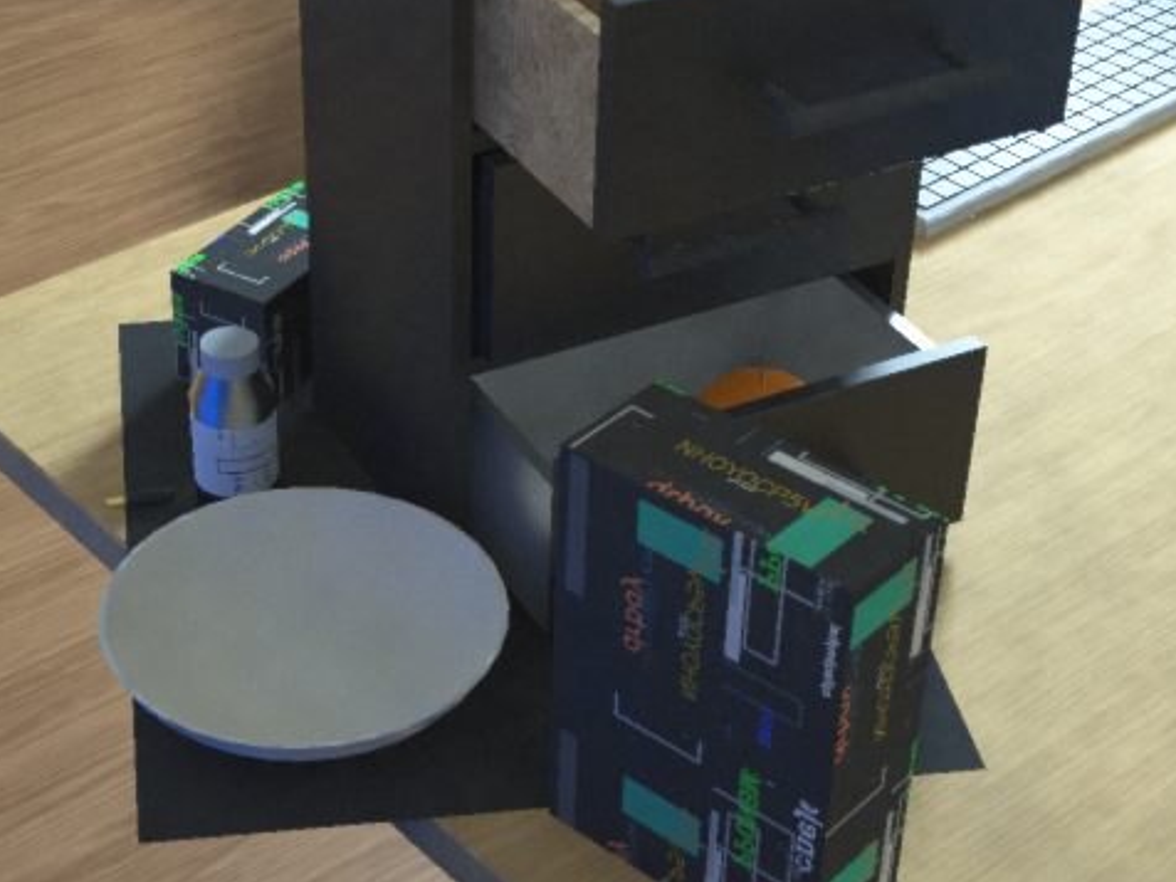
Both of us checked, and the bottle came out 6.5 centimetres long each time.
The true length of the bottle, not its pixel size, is 6.5 centimetres.
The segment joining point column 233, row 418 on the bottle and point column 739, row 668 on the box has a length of 27 centimetres.
